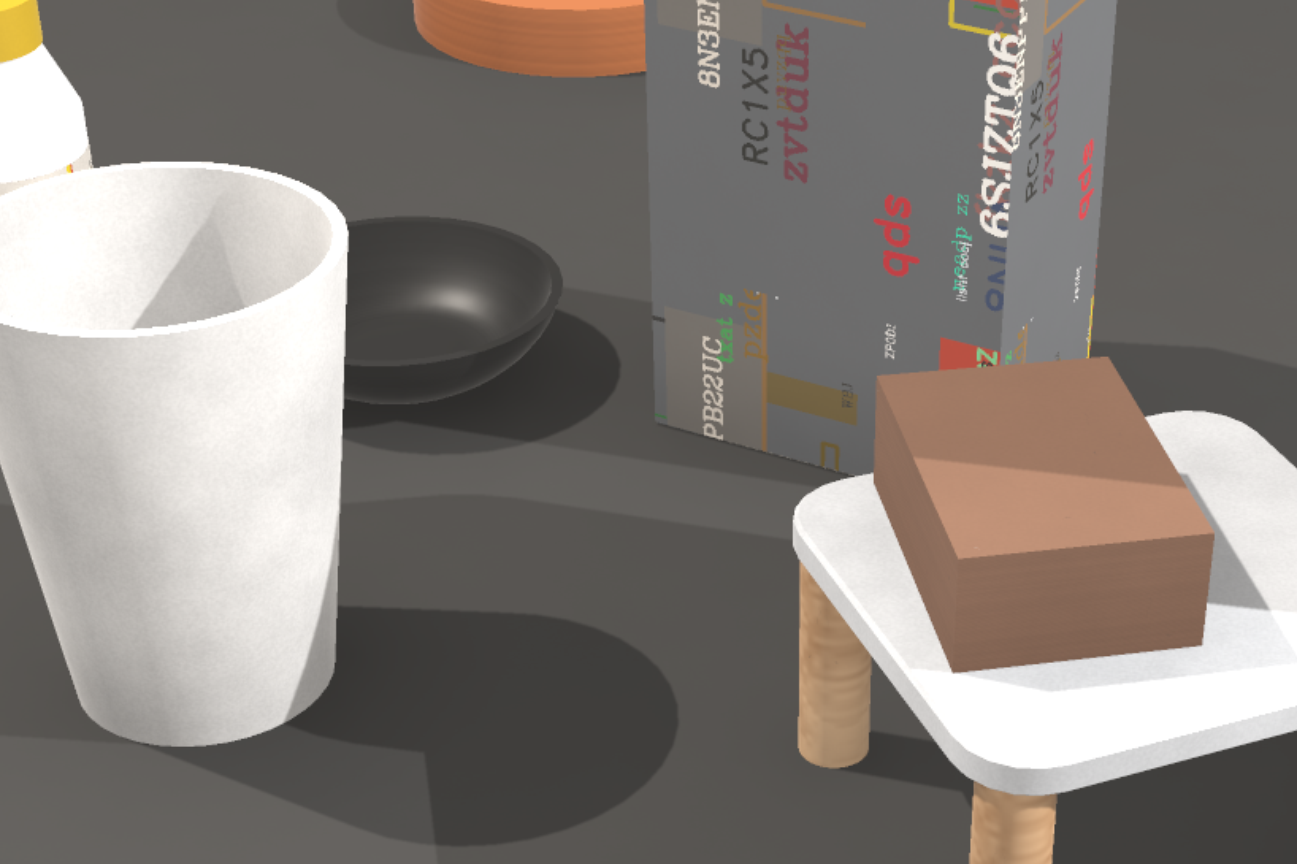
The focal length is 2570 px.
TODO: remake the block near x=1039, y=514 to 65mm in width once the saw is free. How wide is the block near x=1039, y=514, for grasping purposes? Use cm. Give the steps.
Distance from the camera ~ 50.4 cm
Opposite edges: (893, 527), (1189, 494)
Span in pixels = sqrt((1189 - 893)**2 + (527 - 494)**2) = 298 px
True span = distance from the camera * span in pixels / focal length = 50.4 * 298 / 2570 = 5.8 cm
